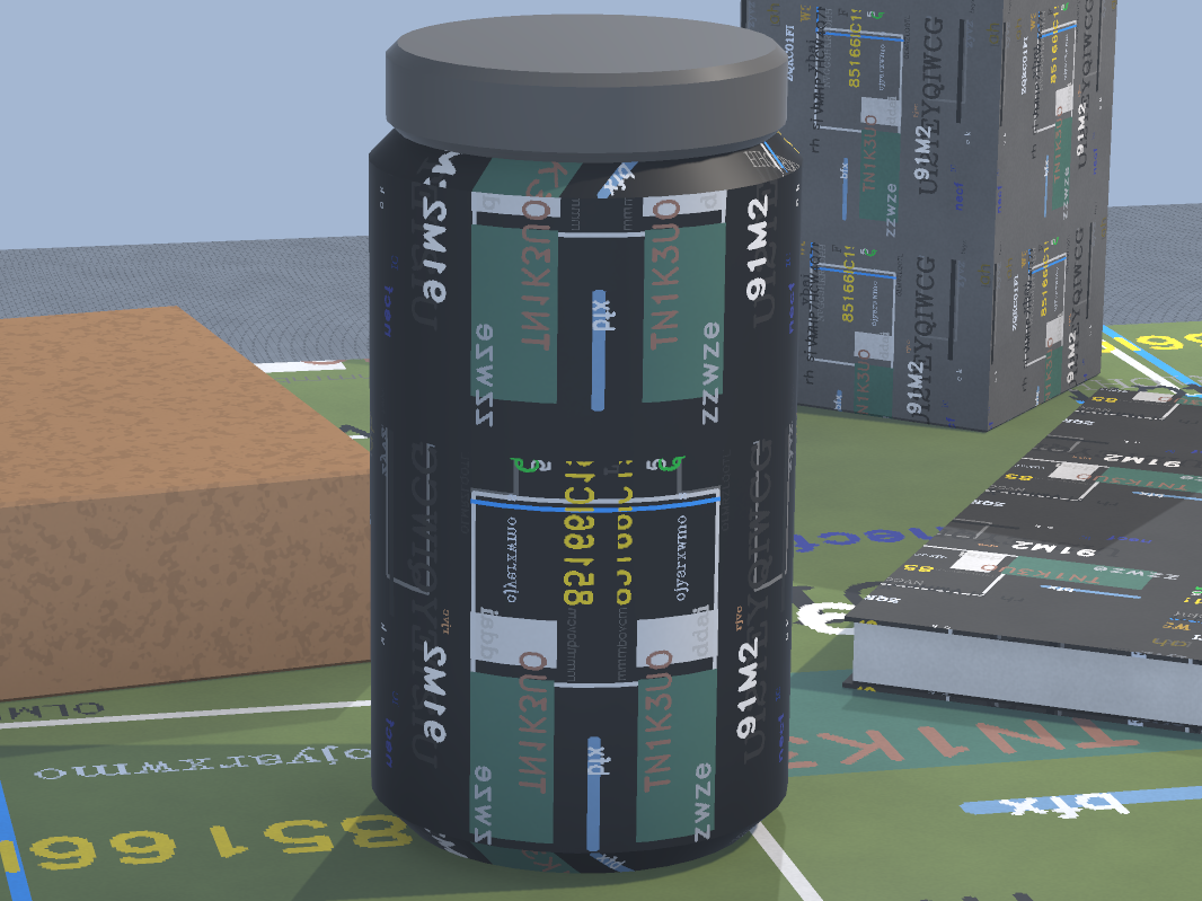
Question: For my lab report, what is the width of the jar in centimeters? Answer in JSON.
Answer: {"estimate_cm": 7.4}

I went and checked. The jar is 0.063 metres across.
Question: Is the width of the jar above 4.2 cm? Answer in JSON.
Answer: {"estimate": true}

